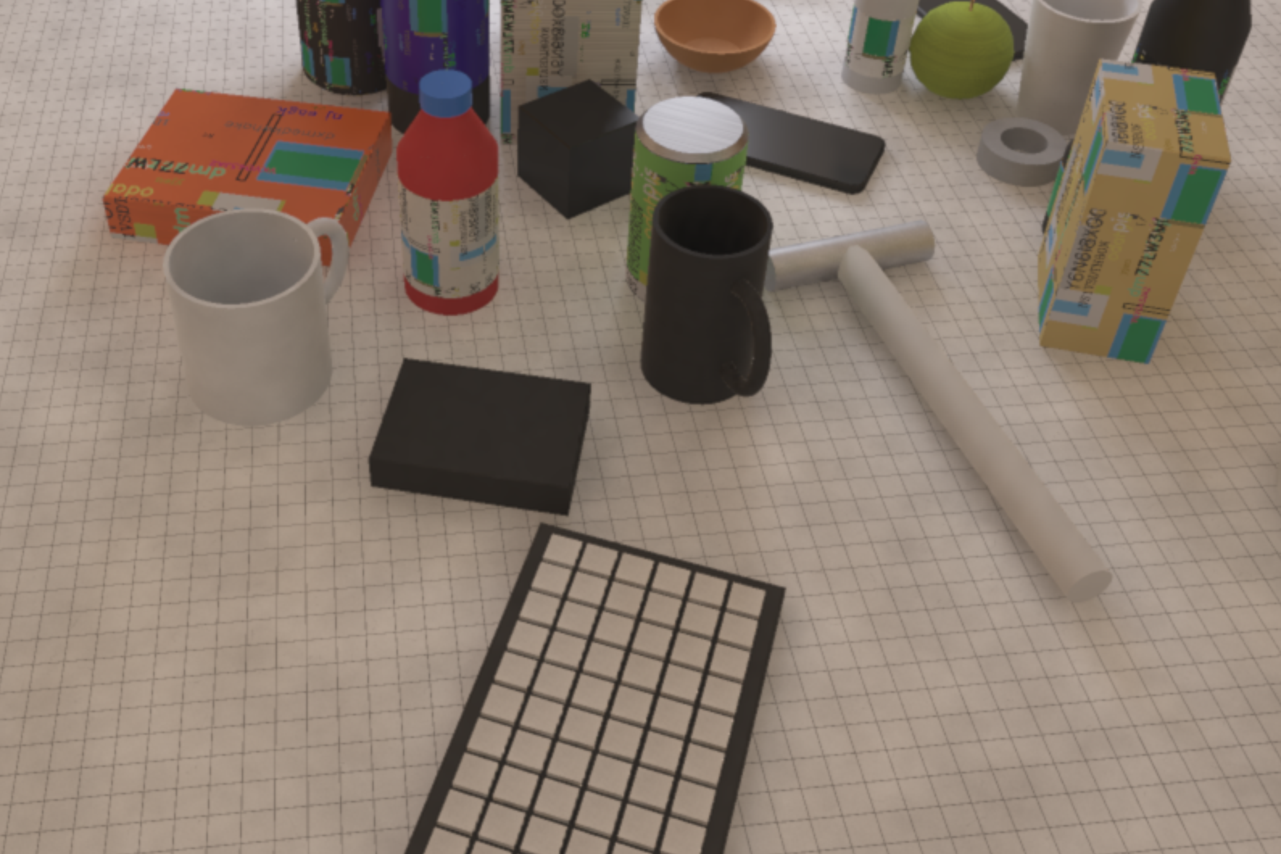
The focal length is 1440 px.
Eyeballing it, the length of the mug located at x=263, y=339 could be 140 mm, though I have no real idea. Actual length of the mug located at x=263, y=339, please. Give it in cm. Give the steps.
Depth ≈ 83.0 cm
Endpoints: (233, 422), (262, 210)
Size in pixels = √((262 − 233)² + (422 − 210)²) = 214 px
True size = depth × size in pixels / focal length = 83.0 × 214 / 1440 = 12.3 cm
